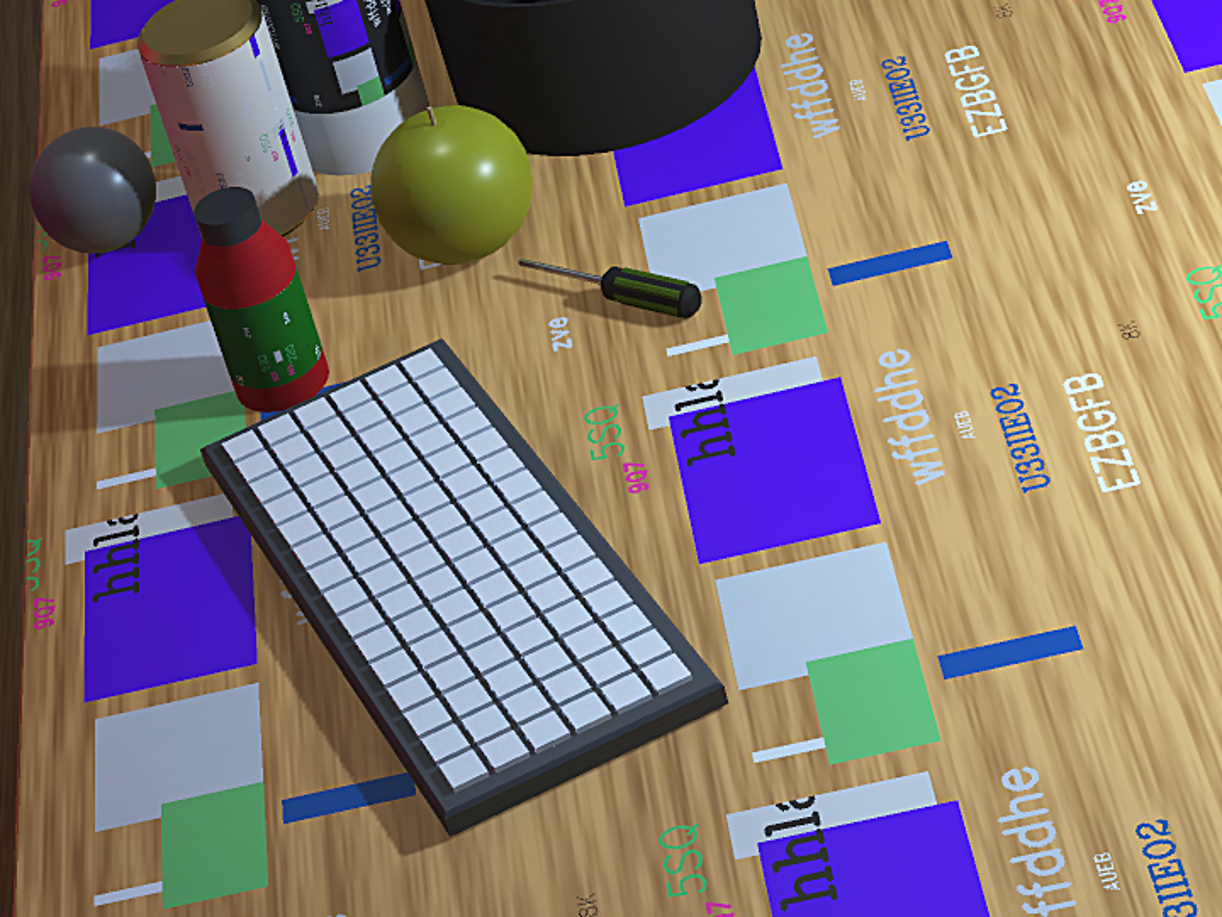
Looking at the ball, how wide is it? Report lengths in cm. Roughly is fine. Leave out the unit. 7
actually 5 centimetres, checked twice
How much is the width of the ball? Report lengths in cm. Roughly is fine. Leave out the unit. 5
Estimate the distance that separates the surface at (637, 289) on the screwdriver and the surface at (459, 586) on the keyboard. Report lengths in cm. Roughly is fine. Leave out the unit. 16
